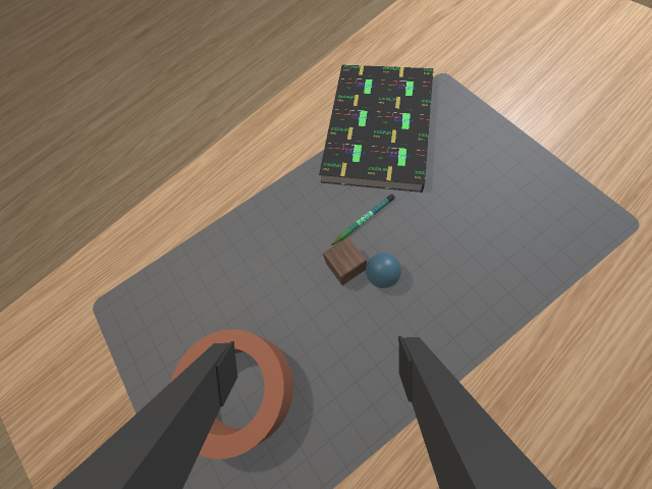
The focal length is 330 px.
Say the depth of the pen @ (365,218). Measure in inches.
about 16.4 inches
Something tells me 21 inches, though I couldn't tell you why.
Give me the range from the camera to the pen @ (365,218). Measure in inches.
about 16.4 inches
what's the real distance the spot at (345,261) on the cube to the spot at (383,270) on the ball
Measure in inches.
about 1.7 inches
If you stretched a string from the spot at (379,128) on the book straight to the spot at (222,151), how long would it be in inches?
about 8.9 inches
